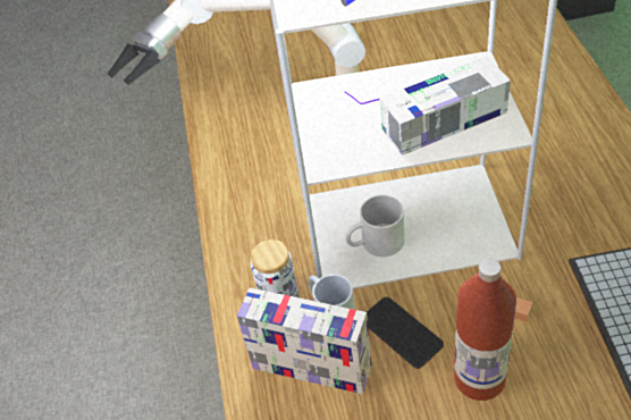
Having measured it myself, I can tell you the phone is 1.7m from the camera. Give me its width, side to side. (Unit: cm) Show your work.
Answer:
Distance from the camera = 170.0 cm (your figure)
Edge pixels: (389, 346), (414, 318)
Size in the image = √((414 - 389)² + (346 - 318)²) = 38 px
Focal length ≈ 820 px
Actual size = distance from the camera × size in the image / focal length = 170.0 × 38 / 820 = 7.9 cm
